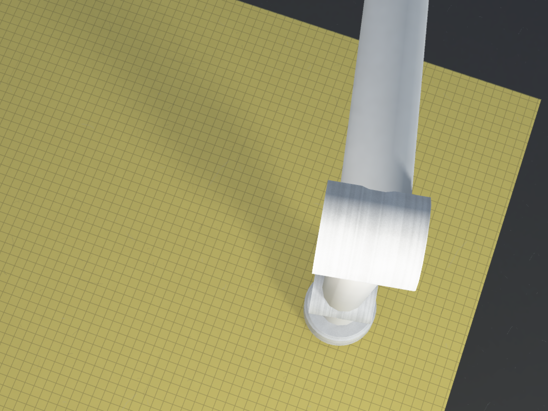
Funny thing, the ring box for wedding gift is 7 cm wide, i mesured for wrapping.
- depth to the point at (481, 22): 242 cm
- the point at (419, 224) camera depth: 83 cm
